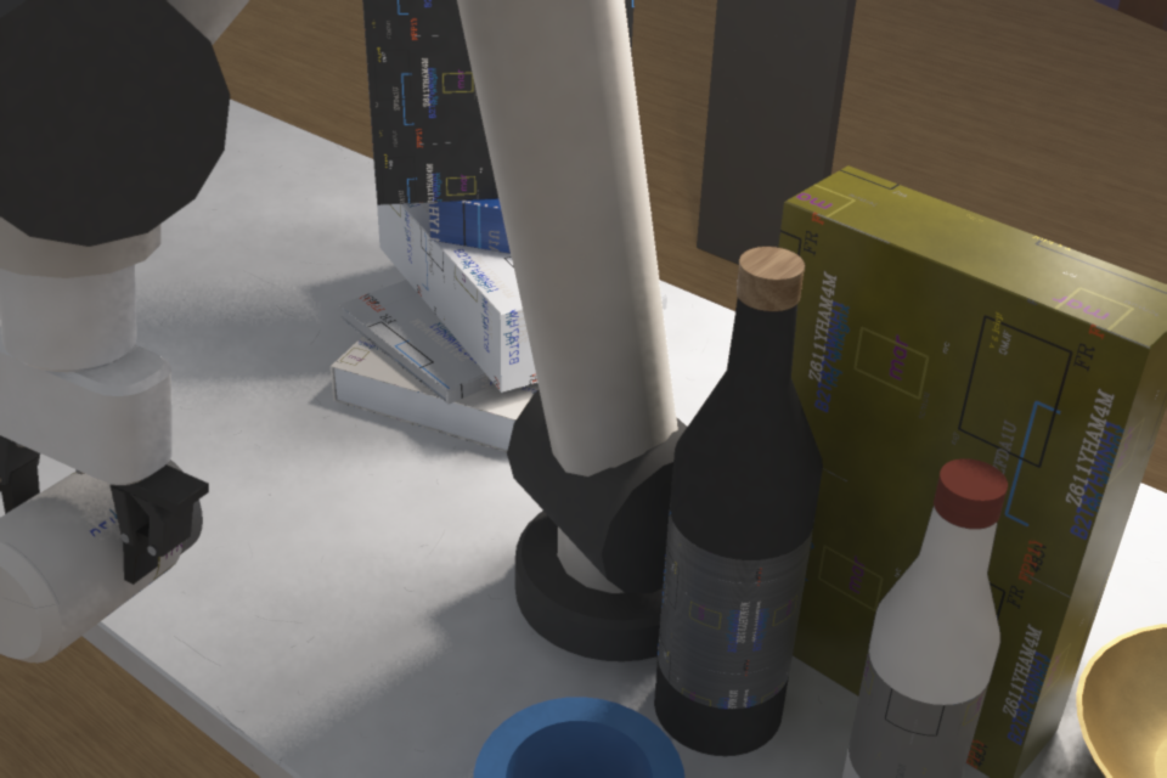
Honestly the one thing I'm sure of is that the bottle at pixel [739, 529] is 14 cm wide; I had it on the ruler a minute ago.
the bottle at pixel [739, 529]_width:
14 cm
